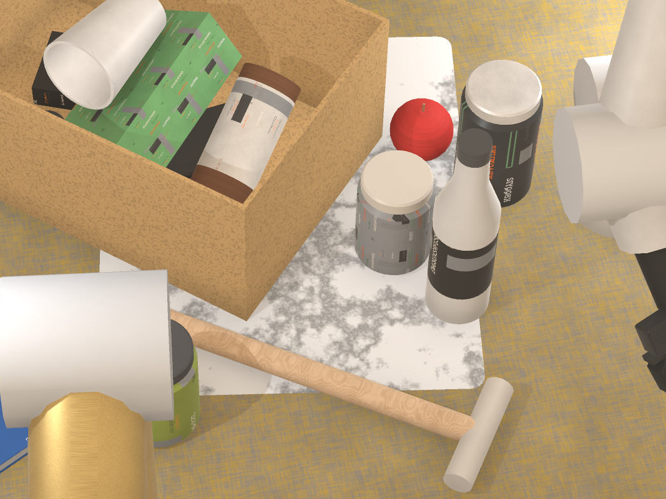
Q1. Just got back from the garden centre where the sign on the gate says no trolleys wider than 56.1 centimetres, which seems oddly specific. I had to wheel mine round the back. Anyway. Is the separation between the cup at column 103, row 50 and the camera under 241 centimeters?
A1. yes

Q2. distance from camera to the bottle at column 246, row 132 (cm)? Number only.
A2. 201

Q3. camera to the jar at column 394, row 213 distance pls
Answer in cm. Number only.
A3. 195

